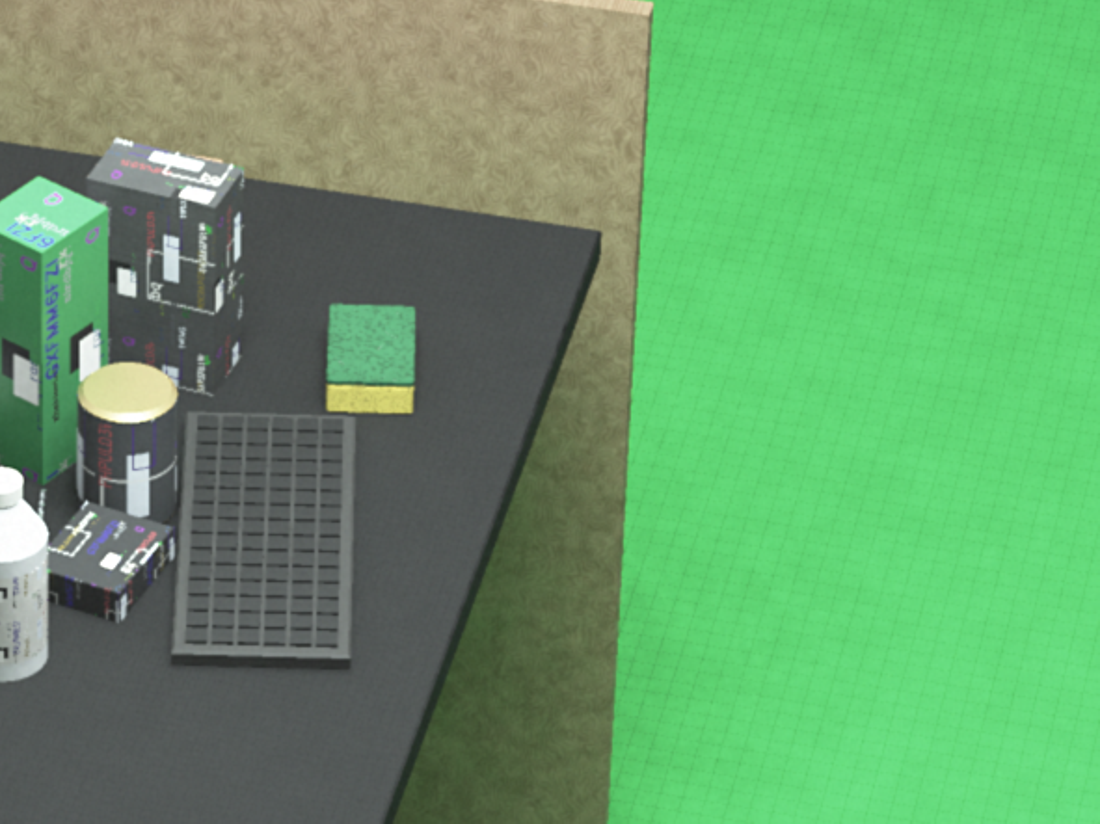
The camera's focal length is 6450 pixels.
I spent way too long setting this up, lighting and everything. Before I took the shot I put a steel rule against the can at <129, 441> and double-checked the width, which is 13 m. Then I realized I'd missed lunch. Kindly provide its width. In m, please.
13 m can't be right. It looks like about 0.07 m.
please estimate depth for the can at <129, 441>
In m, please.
About 4.77 m from the camera.
